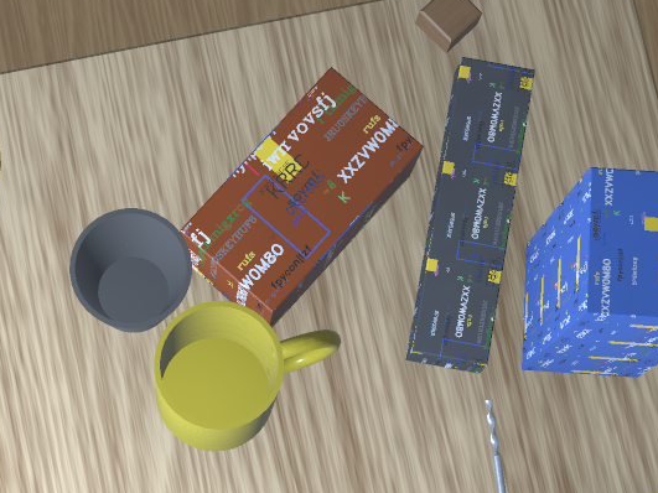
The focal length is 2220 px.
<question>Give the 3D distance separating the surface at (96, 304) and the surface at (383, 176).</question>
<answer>18 cm.</answer>
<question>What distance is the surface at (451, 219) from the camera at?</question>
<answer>126 cm.</answer>
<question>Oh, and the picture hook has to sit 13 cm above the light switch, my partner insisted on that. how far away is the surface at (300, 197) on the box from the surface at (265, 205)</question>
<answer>2 cm.</answer>
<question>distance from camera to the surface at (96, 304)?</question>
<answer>124 cm.</answer>
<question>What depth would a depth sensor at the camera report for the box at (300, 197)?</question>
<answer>121 cm.</answer>
